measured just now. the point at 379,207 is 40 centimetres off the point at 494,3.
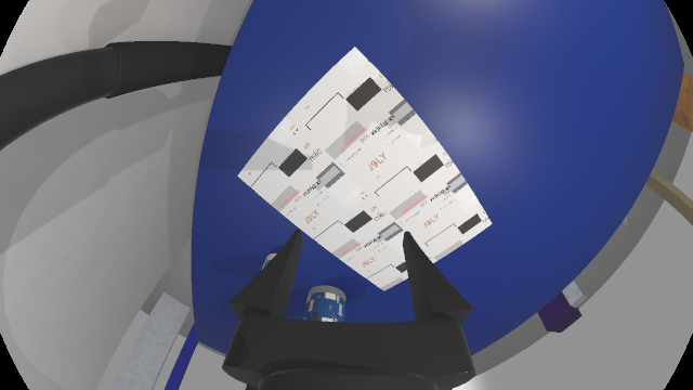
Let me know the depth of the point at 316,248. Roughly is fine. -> about 46 centimetres
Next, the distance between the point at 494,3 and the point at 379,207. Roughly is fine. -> 40 centimetres
